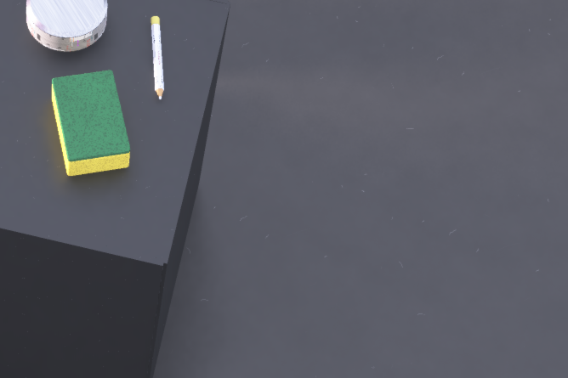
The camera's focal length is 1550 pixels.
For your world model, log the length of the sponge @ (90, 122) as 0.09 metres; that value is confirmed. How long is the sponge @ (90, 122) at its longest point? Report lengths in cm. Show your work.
Physical size ~ 9.0 cm (from the question)
No estimate is needed, so the answer is 9.0 cm.
